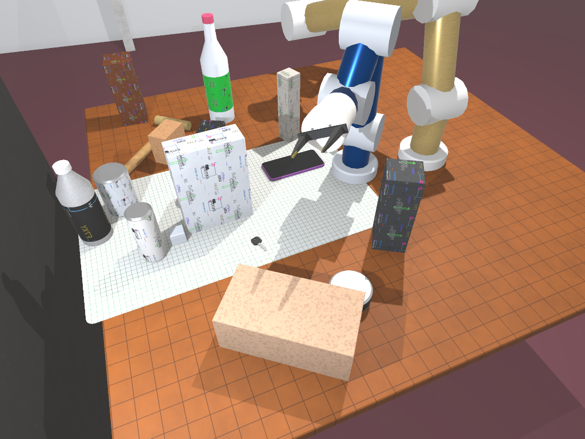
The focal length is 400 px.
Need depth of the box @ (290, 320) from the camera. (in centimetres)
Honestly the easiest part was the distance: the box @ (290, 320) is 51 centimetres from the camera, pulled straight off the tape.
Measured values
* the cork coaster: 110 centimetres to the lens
51
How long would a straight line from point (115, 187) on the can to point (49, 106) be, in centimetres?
182.2
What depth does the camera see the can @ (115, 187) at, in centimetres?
69.1
